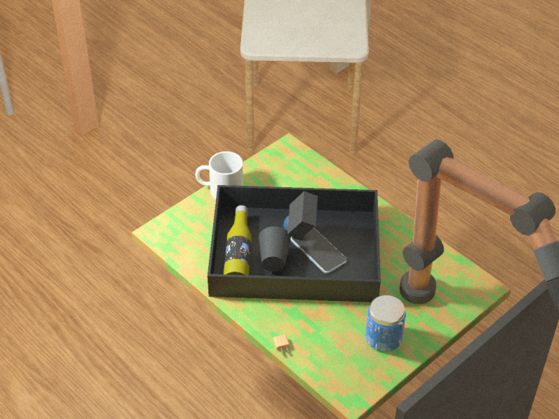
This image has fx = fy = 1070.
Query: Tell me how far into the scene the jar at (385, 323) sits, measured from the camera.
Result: 2.34 m.
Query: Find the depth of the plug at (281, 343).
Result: 2.41 m.
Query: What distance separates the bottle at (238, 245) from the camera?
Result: 2.55 m.
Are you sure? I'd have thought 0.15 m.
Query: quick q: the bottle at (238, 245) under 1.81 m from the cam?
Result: No.
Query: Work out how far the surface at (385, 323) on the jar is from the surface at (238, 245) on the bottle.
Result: 0.42 m.
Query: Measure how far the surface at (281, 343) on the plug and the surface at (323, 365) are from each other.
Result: 0.11 m.
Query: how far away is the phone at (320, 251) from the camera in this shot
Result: 2.61 m.
